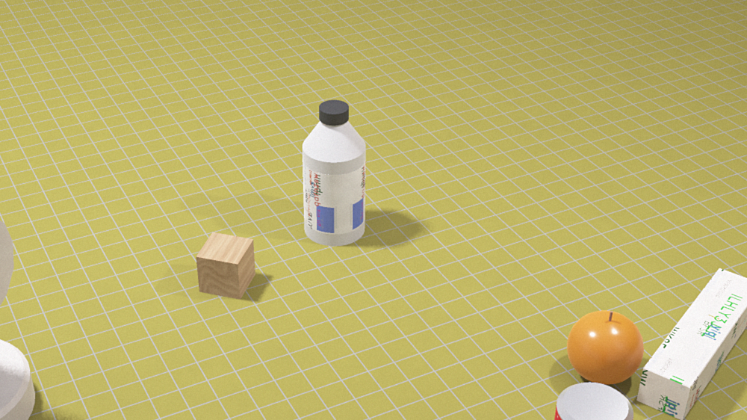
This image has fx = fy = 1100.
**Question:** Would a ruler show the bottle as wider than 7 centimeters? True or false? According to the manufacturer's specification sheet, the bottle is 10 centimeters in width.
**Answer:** true

